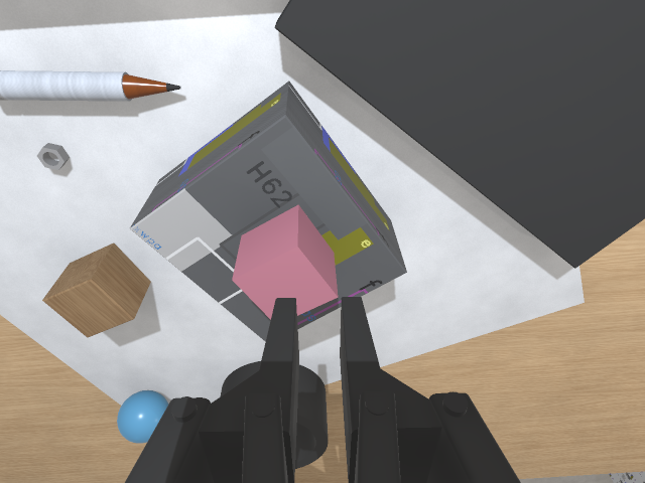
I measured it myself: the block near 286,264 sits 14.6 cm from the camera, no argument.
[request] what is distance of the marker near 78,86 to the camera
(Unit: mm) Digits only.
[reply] 167
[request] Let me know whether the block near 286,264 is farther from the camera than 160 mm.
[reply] no
